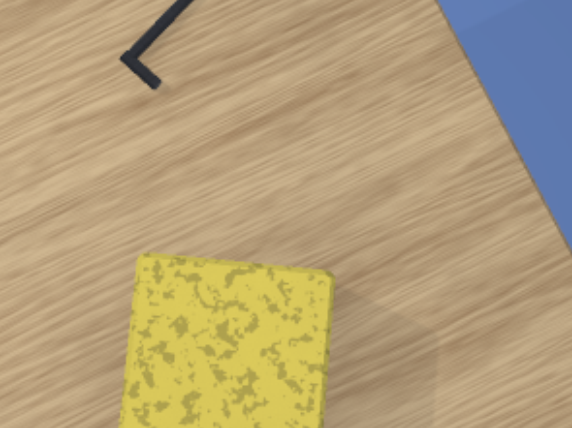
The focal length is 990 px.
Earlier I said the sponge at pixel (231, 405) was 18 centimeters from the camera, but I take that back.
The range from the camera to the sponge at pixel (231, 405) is 35 centimeters.
